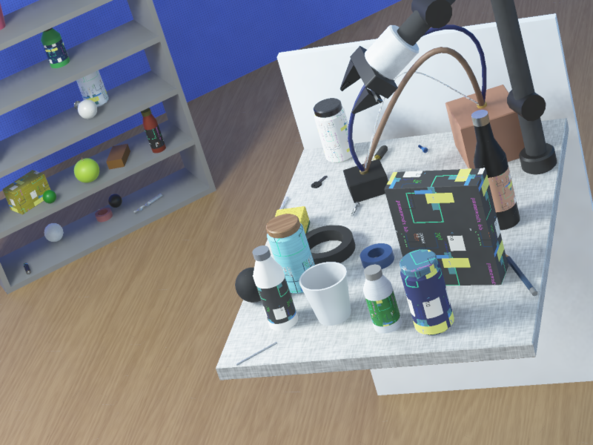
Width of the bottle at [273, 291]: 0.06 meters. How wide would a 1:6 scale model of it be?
0.01 meters
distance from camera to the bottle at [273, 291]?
3.29 meters
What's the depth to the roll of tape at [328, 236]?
3.58 meters
